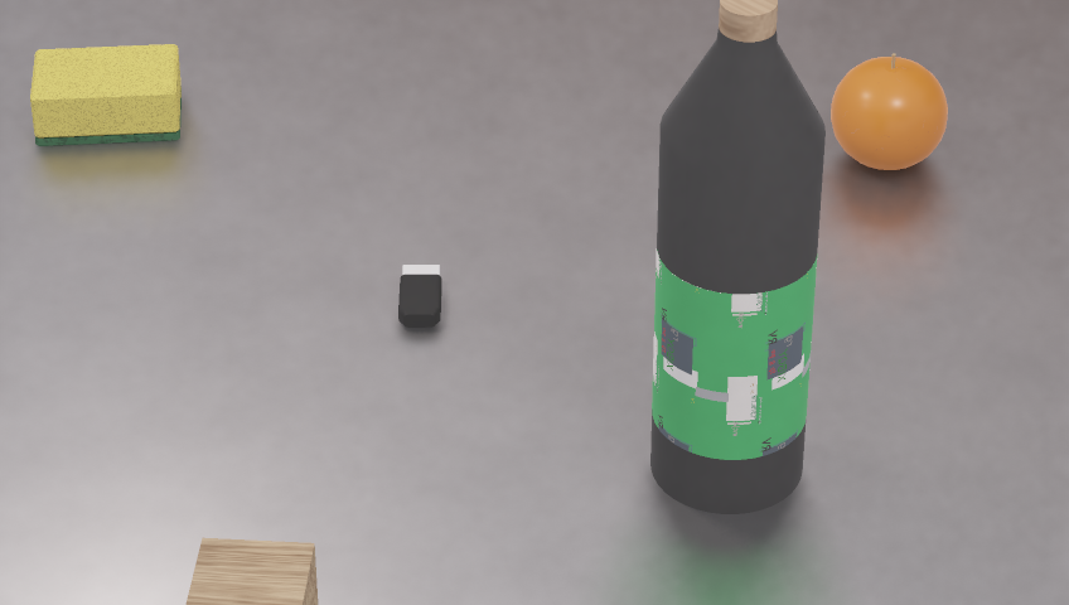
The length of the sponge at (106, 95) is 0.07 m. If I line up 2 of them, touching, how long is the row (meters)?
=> 0.14 m
